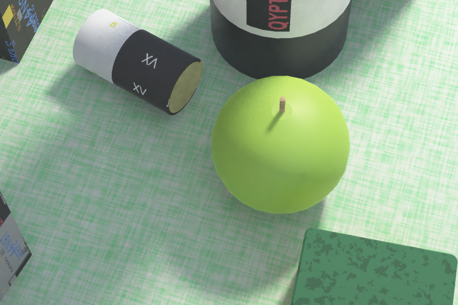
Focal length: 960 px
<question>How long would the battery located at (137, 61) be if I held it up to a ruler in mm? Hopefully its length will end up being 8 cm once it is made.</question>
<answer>It's about 68 mm long.</answer>
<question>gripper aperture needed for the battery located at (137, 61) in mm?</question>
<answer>I'd say 32 mm.</answer>
